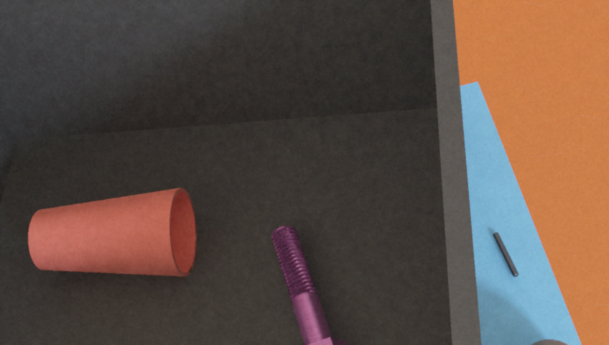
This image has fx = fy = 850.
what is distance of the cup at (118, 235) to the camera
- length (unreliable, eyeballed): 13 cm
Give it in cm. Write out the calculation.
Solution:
Real span ≈ 12.6 cm
Edge pixels: (29, 232), (196, 232)
Span in pixels = 196 - 29 = 167 px
Depth = focal length * real span / span in pixels = 850 * 12.6 / 167 = 64.1 cm
